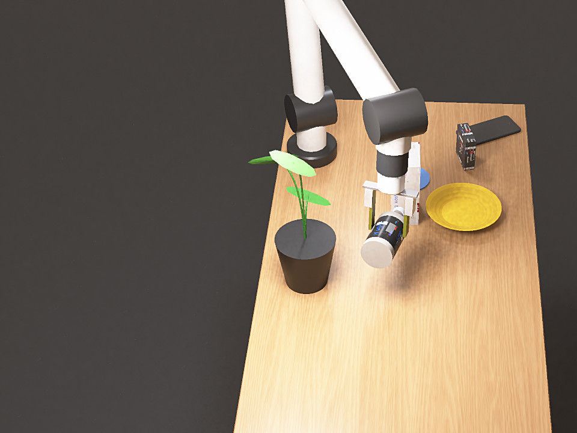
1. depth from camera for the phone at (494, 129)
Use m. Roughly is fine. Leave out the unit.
3.1
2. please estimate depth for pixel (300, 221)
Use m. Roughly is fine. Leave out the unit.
2.7
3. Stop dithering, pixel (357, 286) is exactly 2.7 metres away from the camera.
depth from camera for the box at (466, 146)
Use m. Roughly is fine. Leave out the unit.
3
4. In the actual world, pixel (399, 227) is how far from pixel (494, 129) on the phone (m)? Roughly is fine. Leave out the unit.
0.6
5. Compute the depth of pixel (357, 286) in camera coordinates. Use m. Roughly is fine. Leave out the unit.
2.7
